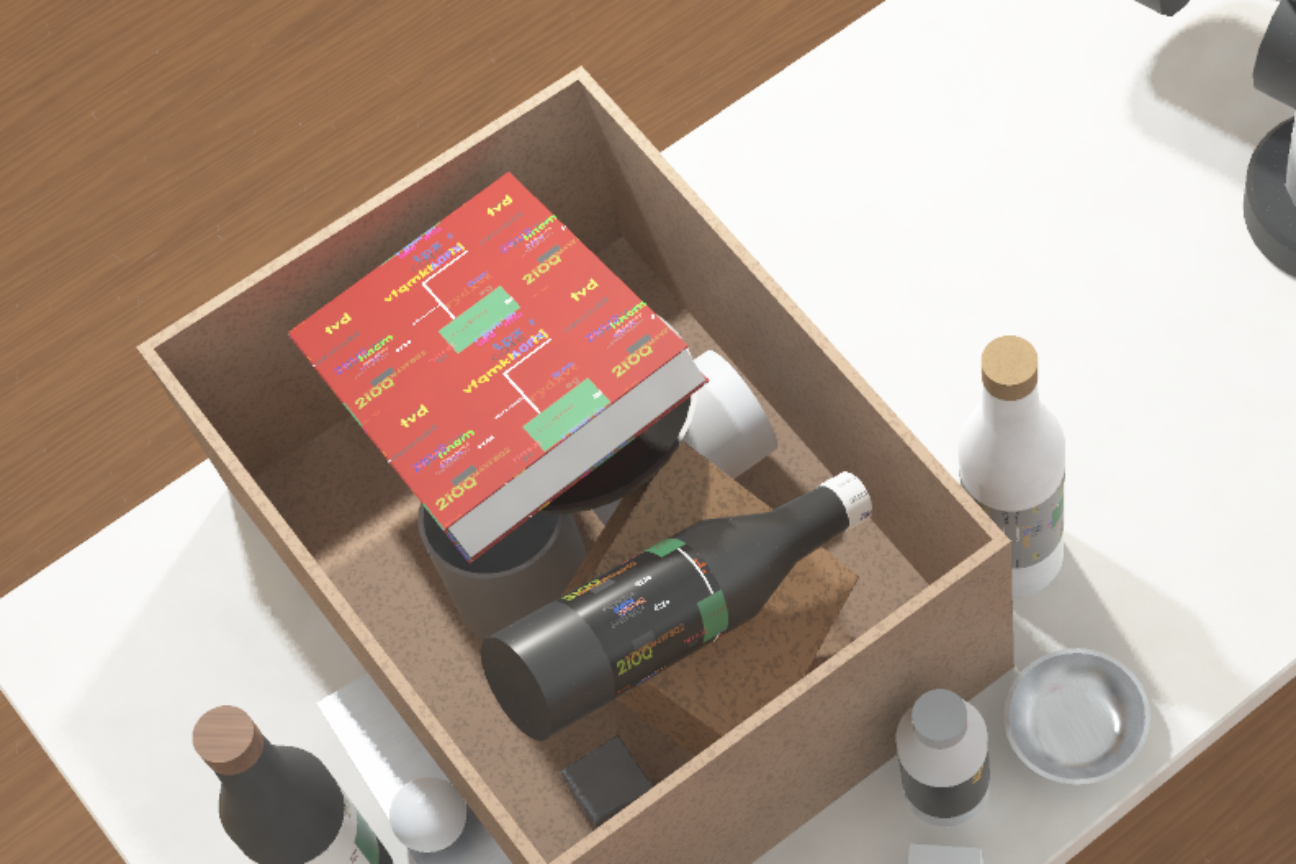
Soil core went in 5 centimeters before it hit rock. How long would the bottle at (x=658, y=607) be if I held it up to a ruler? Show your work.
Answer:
Depth ~ 132.4 cm
Opposite edges: (496, 699), (868, 493)
Apparent size = sqrt((868 - 496)**2 + (699 - 493)**2) = 425 px
Focal length ~ 2480 px
Actual size = depth * apparent size / focal length = 132.4 * 425 / 2480 = 22.7 cm
